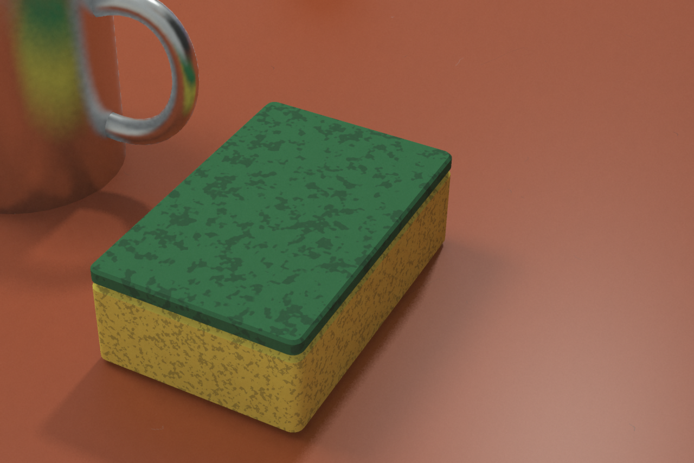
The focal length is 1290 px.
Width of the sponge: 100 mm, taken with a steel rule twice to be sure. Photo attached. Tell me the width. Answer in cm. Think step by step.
True size ≈ 10.0 cm (your figure)
There's nothing to calculate: the width is 10.0 cm.
